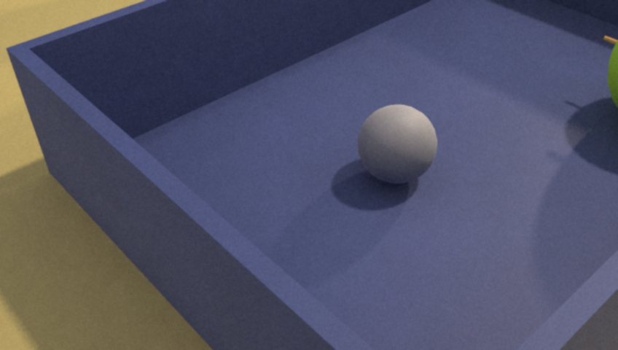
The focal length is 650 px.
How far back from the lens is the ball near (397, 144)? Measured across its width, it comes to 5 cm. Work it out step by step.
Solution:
True size ≈ 5.0 cm (given)
Endpoints: (369, 172), (425, 116)
Size in the image = √((425 - 369)² + (172 - 116)²) = 79 px
Distance = focal length × true size / size in the image = 650 × 5.0 / 79 = 41.1 cm
